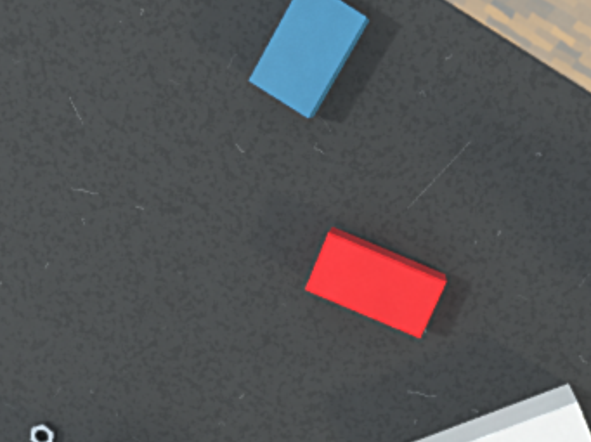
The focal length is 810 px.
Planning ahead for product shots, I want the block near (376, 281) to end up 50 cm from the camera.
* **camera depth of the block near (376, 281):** 41.1 cm
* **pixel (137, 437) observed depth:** 46.7 cm
